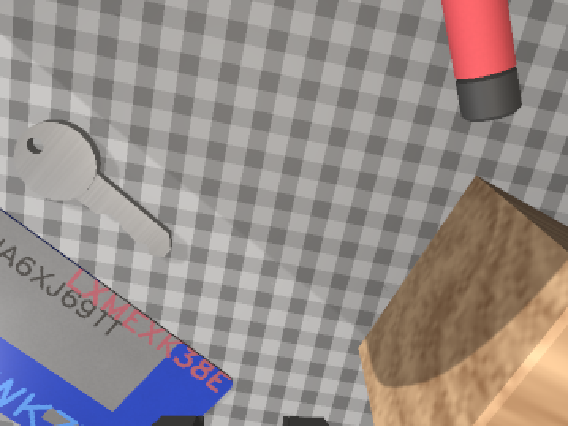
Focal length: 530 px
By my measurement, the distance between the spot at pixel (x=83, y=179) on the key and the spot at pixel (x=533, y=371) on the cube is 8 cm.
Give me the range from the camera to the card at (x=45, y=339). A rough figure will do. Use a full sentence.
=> The z-distance from the camera to the card at (x=45, y=339) is 11 cm.
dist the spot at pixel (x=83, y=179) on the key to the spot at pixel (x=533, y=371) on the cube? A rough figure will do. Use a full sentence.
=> In the real scene, the spot at pixel (x=83, y=179) on the key and the spot at pixel (x=533, y=371) on the cube are separated by 8 cm, point to point.
